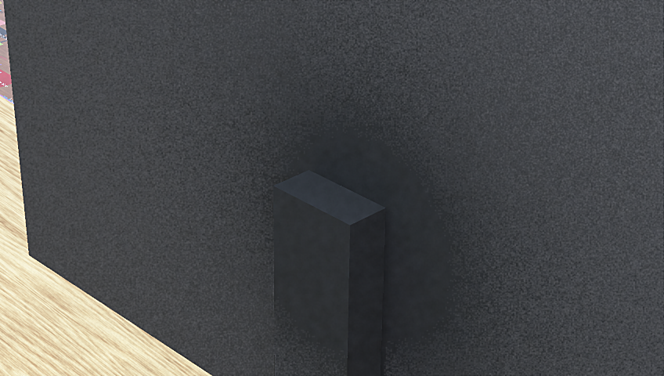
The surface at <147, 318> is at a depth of 0.938 m.
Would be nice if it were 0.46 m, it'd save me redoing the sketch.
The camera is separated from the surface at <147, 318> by 0.938 m.
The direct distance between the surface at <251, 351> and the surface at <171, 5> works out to 0.207 m.
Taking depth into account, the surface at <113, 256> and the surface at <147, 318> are 0.045 m apart.
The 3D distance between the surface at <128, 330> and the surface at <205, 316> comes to 0.26 m.
